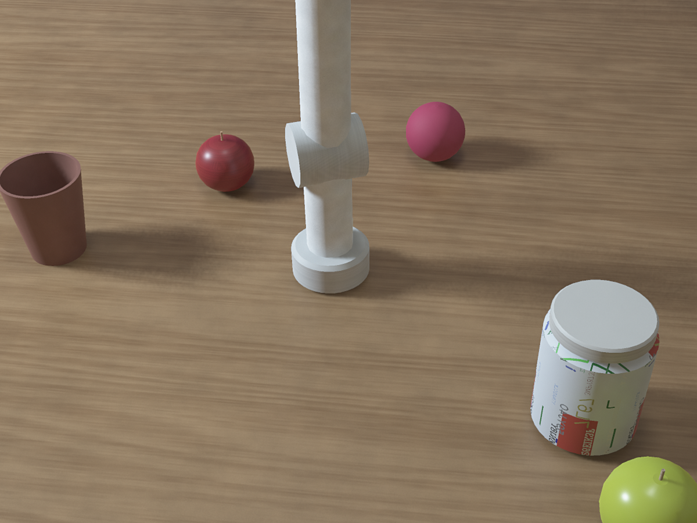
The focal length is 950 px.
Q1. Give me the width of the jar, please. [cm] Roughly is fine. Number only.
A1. 8

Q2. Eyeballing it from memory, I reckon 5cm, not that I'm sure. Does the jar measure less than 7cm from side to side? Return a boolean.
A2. false

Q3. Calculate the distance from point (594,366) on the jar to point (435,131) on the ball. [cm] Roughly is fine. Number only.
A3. 41

